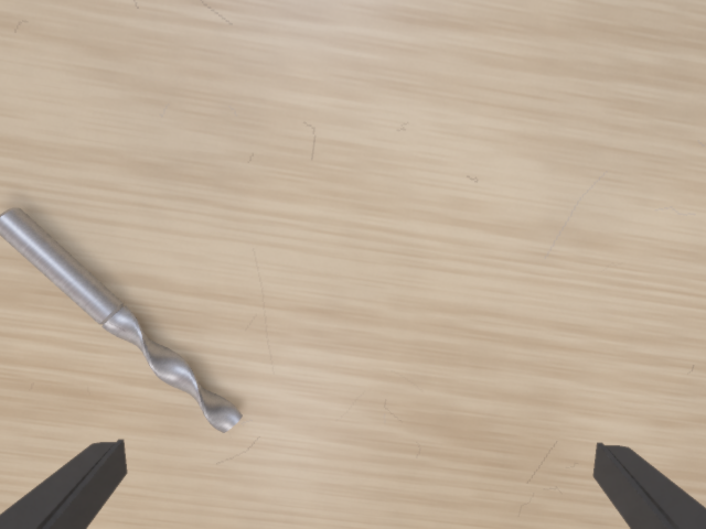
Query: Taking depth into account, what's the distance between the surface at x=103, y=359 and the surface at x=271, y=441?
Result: The distance from the surface at x=103, y=359 to the surface at x=271, y=441 is 2.3 inches.
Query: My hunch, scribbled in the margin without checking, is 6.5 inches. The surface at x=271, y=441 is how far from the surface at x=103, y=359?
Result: Taking depth into account, the surface at x=103, y=359 and the surface at x=271, y=441 are 2.3 inches apart.
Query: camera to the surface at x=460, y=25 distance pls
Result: Along the camera's viewing axis, the surface at x=460, y=25 is 5.3 inches out.
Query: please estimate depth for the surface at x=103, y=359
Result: The distance between the lens and the surface at x=103, y=359 is 6.1 inches.
